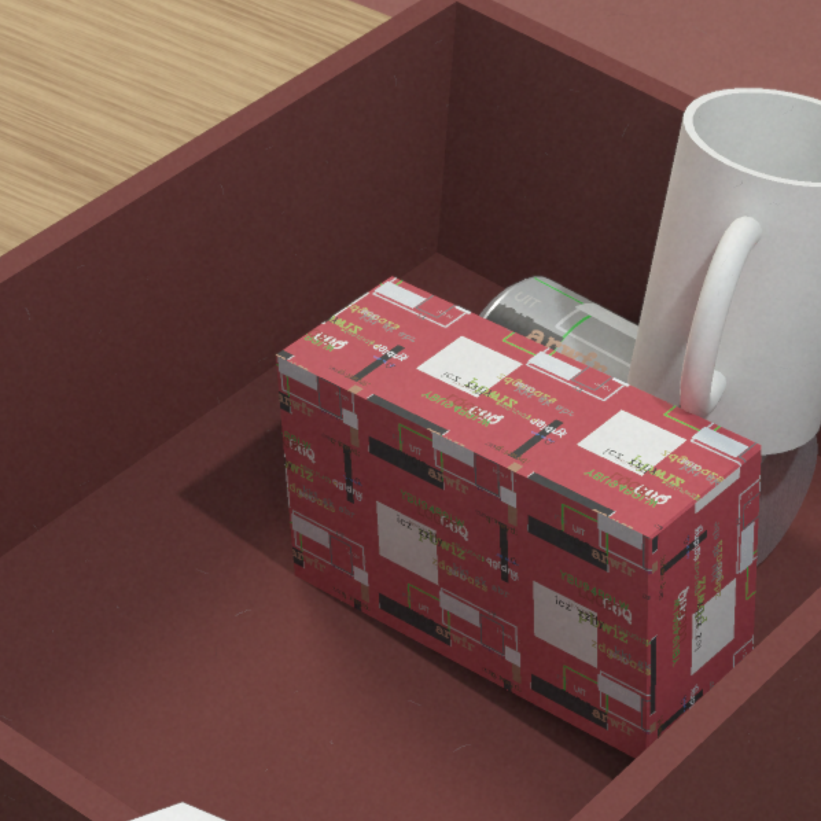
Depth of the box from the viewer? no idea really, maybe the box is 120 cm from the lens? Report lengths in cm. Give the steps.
True span ≈ 17.4 cm
Opposite edges: (280, 409), (753, 626)
Apparent span = √((753 − 280)² + (626 − 409)²) = 520 px
Focal length ≈ 2950 px
Distance = focal length × true span ÷ apparent span = 2950 × 17.4 ÷ 520 = 98.7 cm
